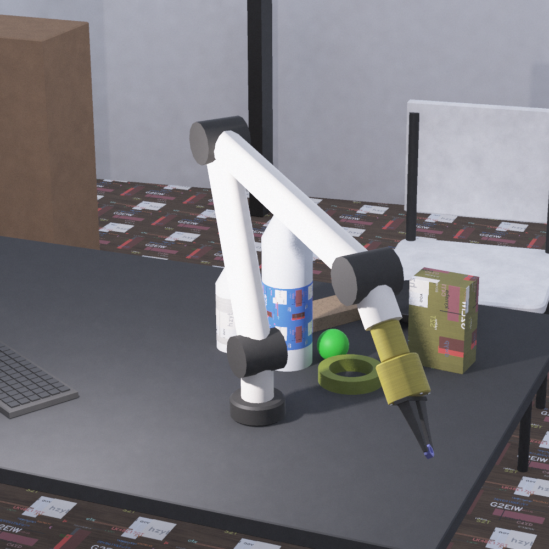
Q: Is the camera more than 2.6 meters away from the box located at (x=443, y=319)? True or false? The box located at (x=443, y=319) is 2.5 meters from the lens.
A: false
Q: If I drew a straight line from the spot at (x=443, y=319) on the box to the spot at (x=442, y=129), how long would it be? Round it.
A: 1.4 meters
